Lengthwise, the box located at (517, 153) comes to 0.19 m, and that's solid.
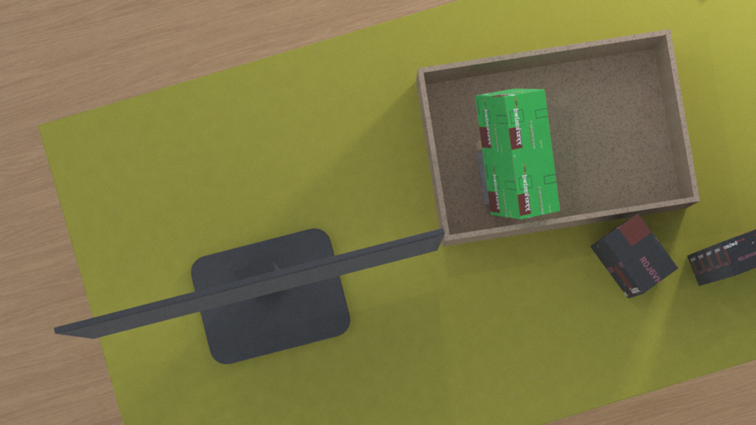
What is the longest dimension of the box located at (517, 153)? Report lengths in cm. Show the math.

Real span ~ 19.0 cm (given)
No estimate is needed, so the answer is 19.0 cm.
